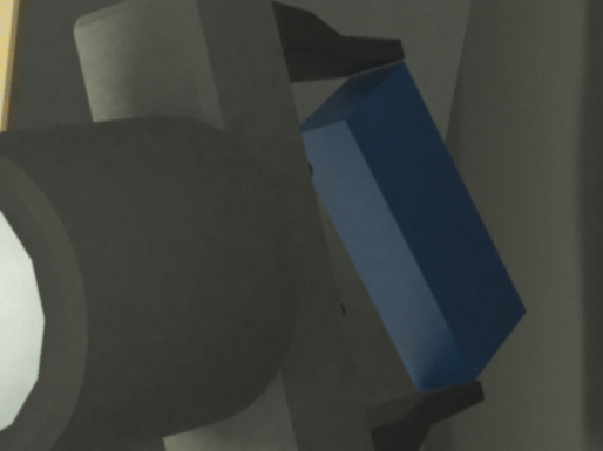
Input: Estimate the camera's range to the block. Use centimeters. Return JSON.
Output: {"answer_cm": 60.3}
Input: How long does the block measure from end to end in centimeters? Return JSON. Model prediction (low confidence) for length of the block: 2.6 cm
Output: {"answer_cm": 8.3}
